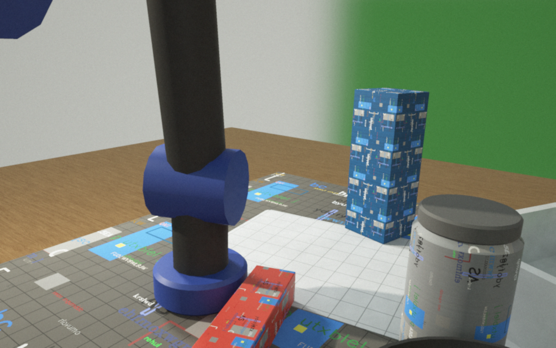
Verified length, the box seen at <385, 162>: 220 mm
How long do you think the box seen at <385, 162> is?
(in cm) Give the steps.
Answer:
Real size = 22.0 cm, as given
So the length is 22.0 cm.
